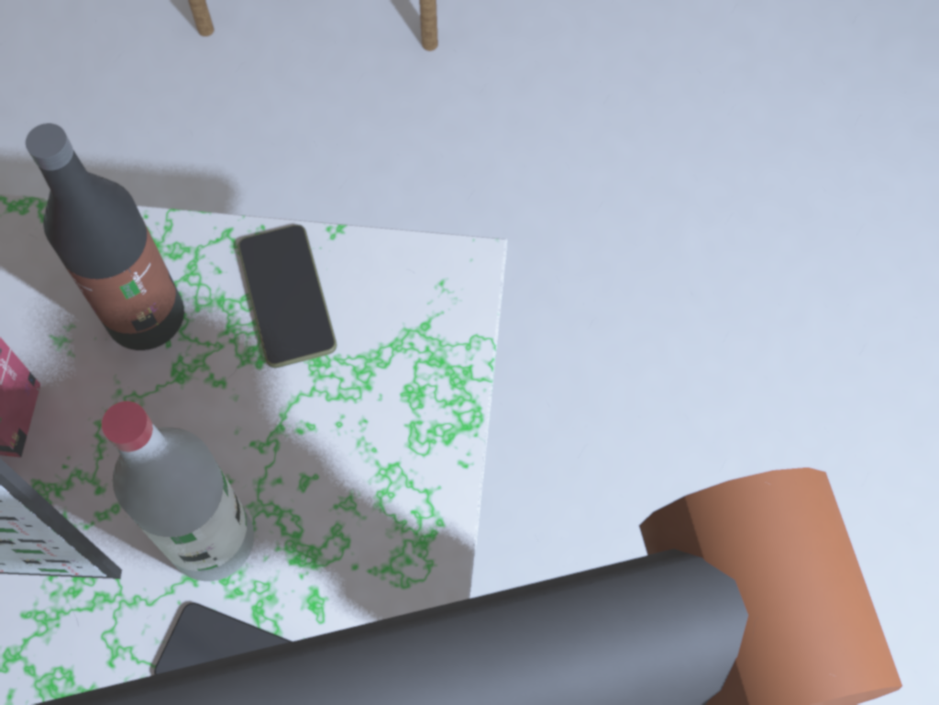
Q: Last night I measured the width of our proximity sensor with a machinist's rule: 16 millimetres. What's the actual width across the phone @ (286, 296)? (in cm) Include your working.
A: Depth ≈ 118.8 cm
Edges: (252, 304), (321, 287)
Size in the image = √((321 − 252)² + (304 − 287)²) = 71 px
Focal length ≈ 1250 px
True size = depth × size in the image ÷ focal length = 118.8 × 71 ÷ 1250 = 6.7 cm
